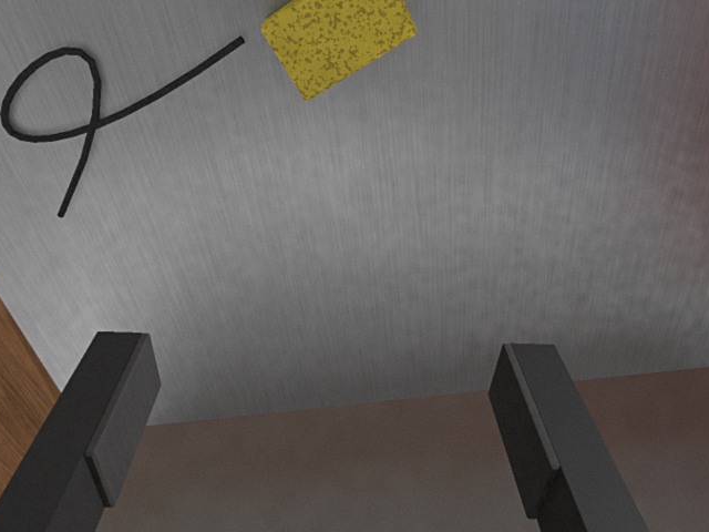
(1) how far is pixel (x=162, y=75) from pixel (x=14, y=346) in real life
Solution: 59.9 inches
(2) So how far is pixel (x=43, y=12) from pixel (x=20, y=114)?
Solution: 3.2 inches
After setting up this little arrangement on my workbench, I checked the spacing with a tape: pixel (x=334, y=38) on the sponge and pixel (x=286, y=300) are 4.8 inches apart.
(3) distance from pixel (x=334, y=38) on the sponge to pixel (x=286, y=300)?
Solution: 4.8 inches
